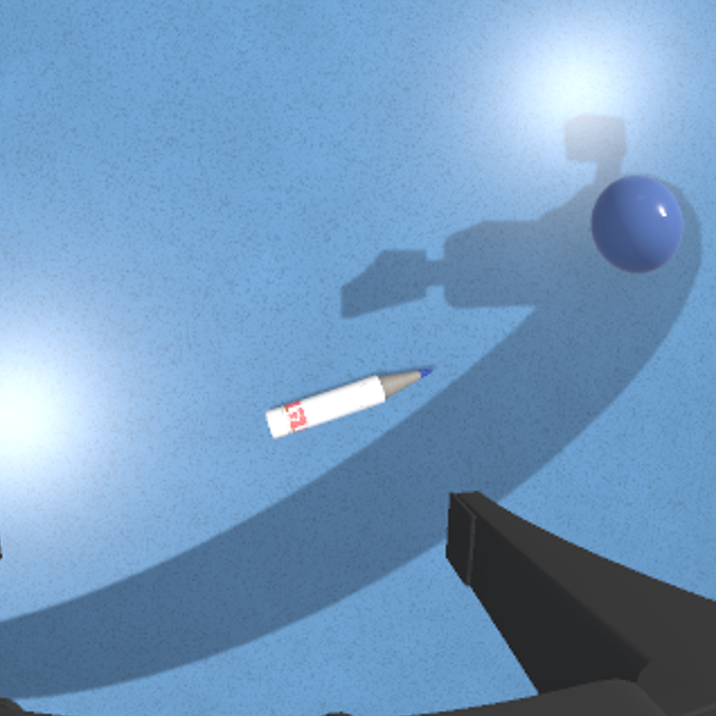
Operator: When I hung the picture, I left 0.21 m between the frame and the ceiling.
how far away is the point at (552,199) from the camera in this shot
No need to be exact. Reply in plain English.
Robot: The distance between the lens and the point at (552,199) is 0.43 m.
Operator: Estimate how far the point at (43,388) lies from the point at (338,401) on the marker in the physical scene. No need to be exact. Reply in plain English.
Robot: From the point at (338,401) on the marker to the point at (43,388) it is 0.19 m.
